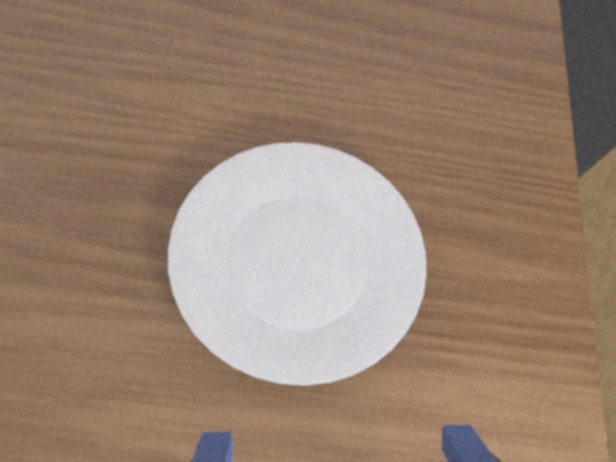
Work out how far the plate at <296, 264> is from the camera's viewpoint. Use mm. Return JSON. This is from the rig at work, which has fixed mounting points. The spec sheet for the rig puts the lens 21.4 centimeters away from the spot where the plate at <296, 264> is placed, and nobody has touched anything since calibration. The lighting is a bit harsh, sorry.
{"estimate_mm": 214}
